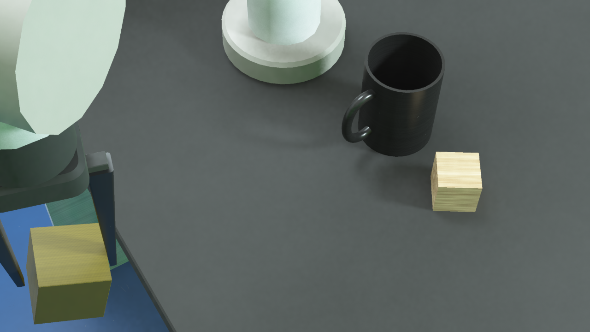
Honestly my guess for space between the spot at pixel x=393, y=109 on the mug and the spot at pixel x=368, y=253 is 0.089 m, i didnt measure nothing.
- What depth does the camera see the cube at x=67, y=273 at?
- About 0.679 m.
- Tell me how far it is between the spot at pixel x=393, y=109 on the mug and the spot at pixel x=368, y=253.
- roughly 0.143 m
